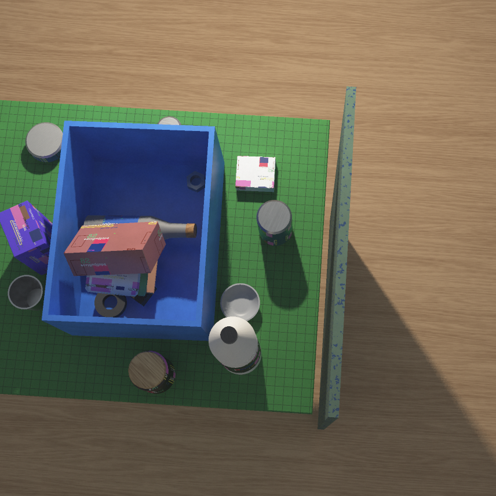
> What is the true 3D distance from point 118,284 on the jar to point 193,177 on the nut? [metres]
0.32 m.
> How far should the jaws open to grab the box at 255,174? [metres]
0.08 m.
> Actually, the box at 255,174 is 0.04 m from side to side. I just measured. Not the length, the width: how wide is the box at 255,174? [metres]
0.04 m.
